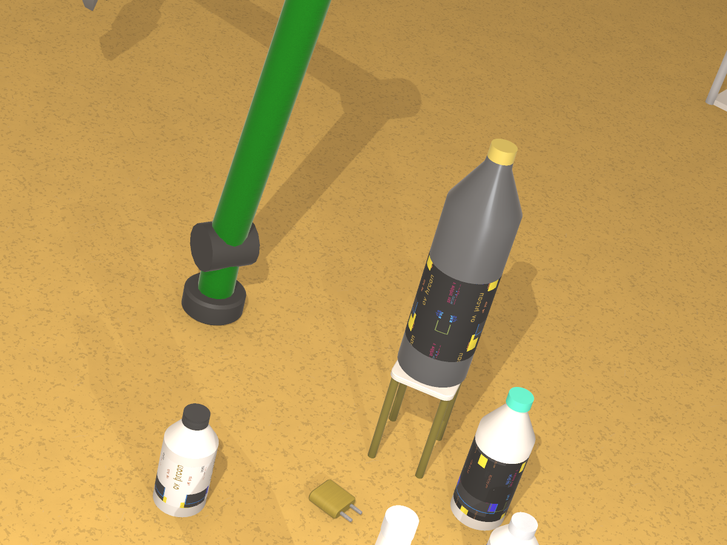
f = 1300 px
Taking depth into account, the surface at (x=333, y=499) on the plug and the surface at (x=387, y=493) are 0.08 m apart.
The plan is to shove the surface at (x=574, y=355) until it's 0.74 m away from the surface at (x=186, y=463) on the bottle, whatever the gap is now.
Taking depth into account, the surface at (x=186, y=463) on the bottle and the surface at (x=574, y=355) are 0.71 m apart.
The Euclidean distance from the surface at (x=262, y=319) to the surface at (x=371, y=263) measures 0.25 m.
